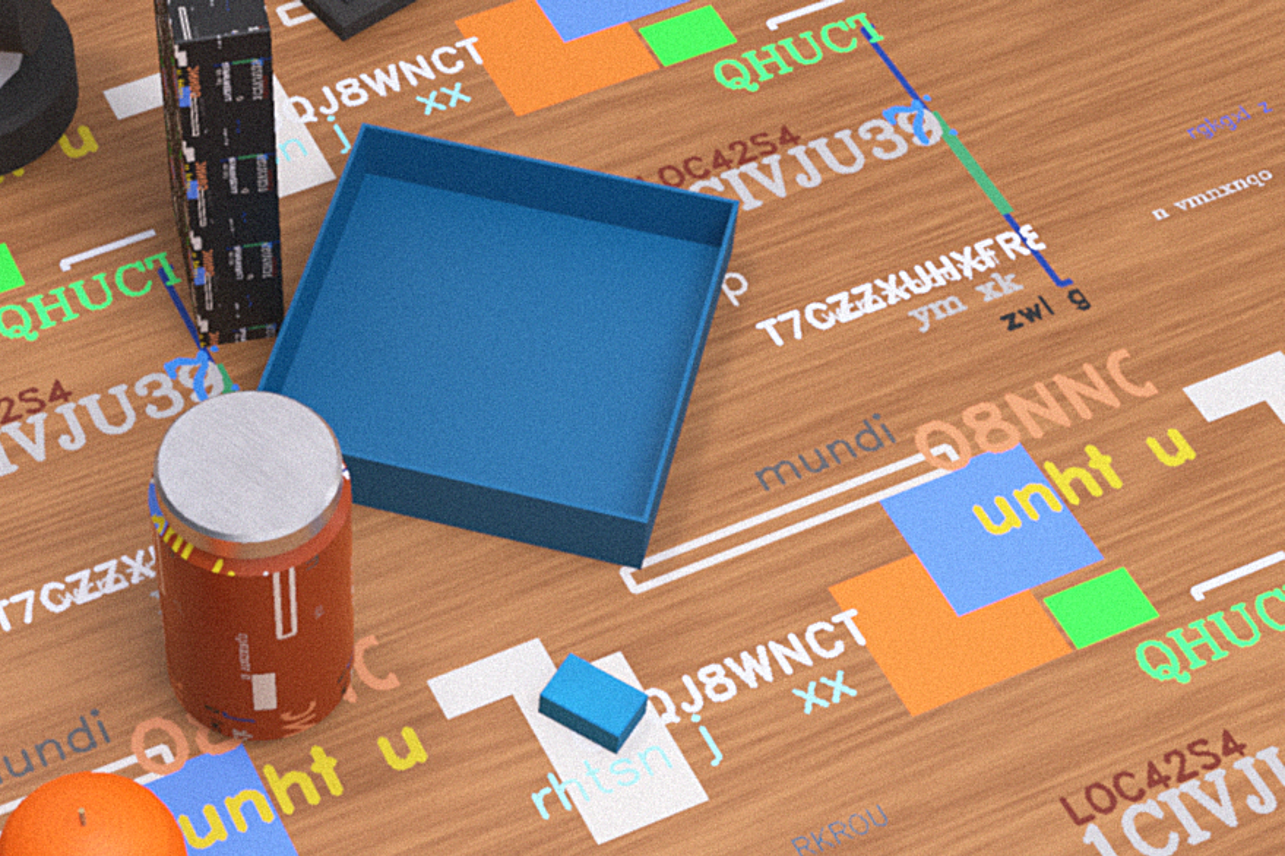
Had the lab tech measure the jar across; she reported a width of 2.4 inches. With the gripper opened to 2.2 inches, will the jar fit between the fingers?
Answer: No
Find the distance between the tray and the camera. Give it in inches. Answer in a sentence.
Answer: That's 42.4 inches.
